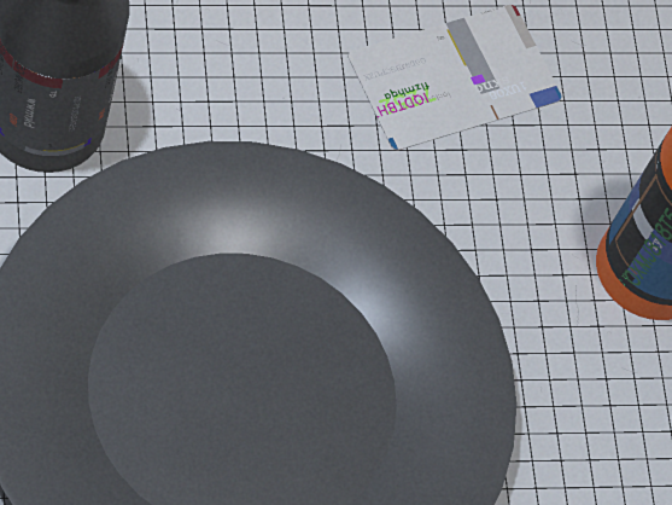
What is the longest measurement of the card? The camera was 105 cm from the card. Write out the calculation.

Depth = 105.0 cm (your figure)
Endpoints: (369, 102), (538, 51)
Size in pixels = sqrt((538 - 369)^2 + (102 - 51)^2) = 177 px
Focal length ≈ 2510 px
Physical size = depth * size in pixels / focal length = 105.0 * 177 / 2510 = 7.4 cm
